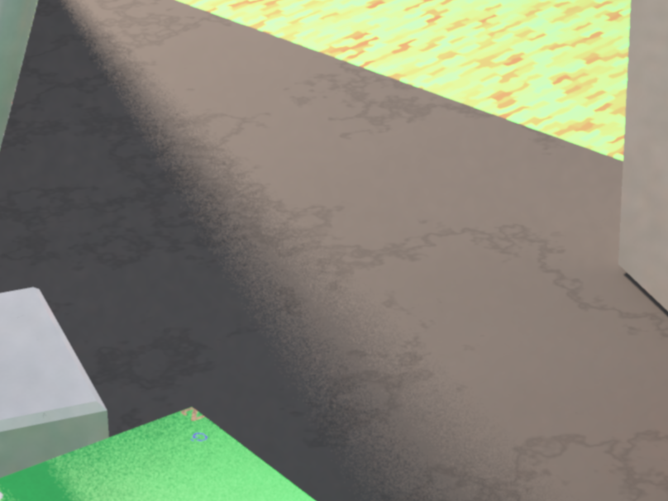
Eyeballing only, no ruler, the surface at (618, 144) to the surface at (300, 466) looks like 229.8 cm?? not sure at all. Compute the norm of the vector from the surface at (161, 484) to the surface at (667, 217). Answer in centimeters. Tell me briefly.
A string stretched from the surface at (161, 484) to the surface at (667, 217) would measure 19.7 cm.
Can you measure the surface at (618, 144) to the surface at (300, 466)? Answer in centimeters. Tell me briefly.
The distance from the surface at (618, 144) to the surface at (300, 466) is 164.7 cm.
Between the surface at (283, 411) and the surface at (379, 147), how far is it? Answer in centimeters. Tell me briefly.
As the crow flies, the surface at (379, 147) to the surface at (283, 411) is 16.8 cm.
